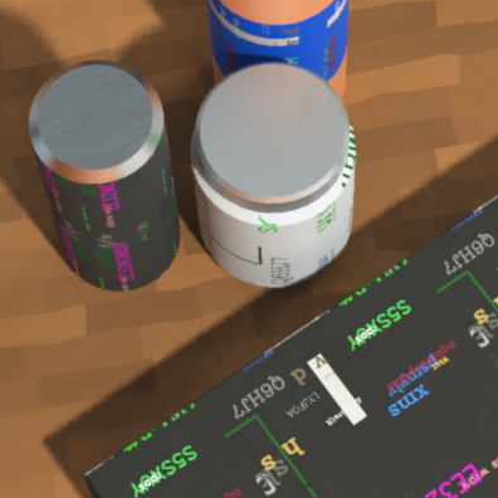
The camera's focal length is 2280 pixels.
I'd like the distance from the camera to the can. 88.2 cm
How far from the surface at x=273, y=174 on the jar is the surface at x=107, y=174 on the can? 7.2 cm
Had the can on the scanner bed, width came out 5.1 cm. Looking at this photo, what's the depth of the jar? 92.2 cm
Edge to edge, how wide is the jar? 6.6 cm
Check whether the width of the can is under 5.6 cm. Yes
